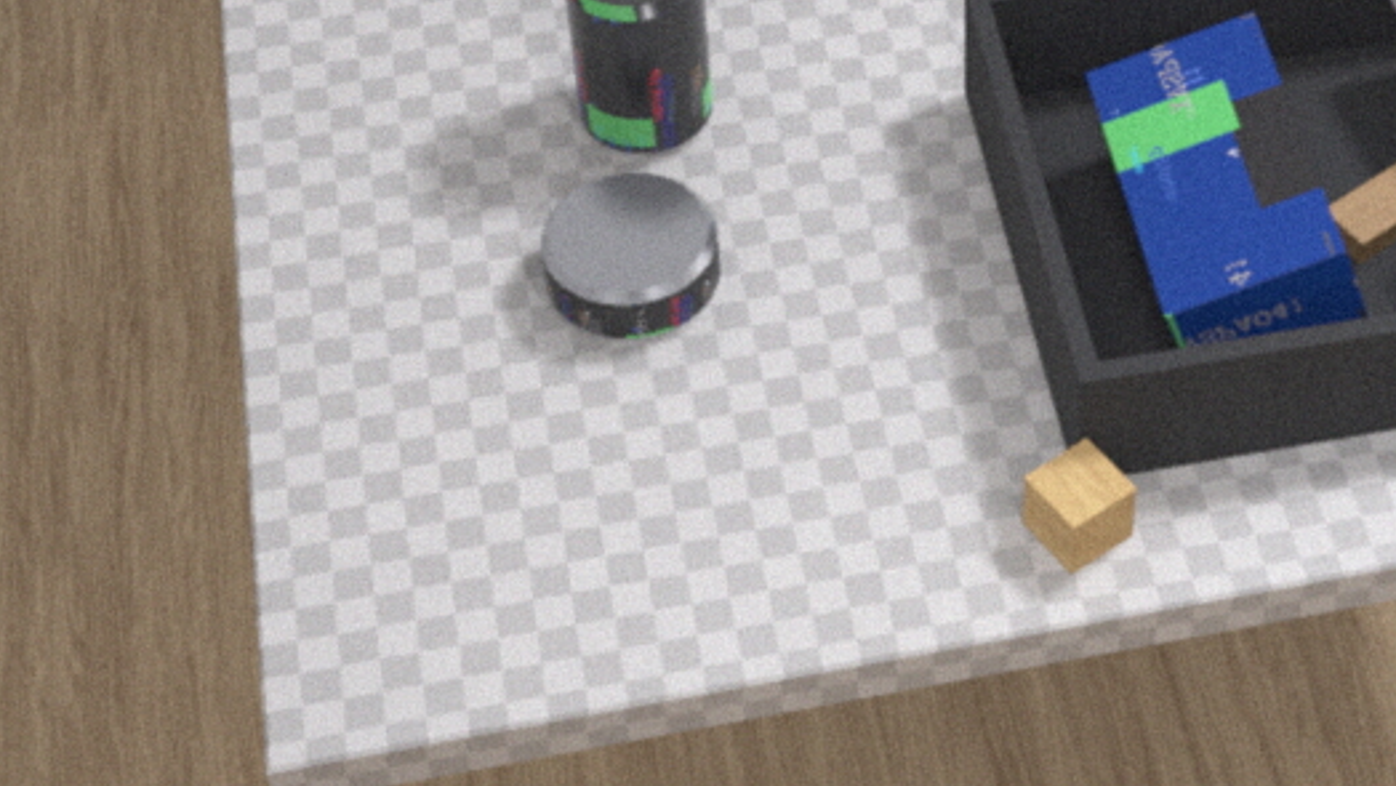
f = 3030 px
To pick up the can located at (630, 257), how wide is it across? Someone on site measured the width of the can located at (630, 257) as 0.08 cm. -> That 0.08 cm doesn't fit this picture. I'd estimate 0.08 metres.
